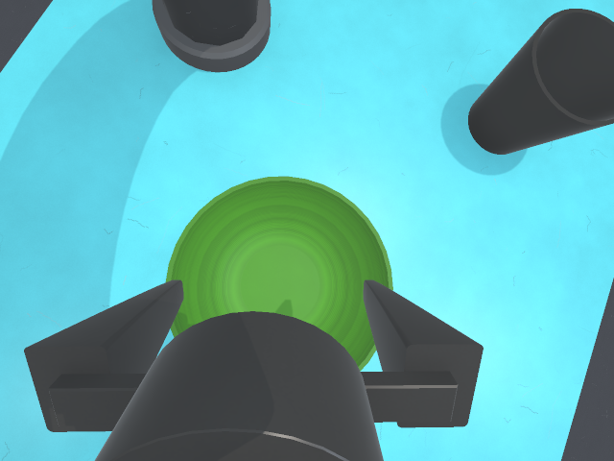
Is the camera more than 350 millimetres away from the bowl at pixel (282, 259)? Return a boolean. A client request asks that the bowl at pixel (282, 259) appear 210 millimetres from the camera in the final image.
false

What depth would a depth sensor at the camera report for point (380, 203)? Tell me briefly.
Close to 277 millimetres.

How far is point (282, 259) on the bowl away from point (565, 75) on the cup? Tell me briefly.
It's about 263 millimetres.

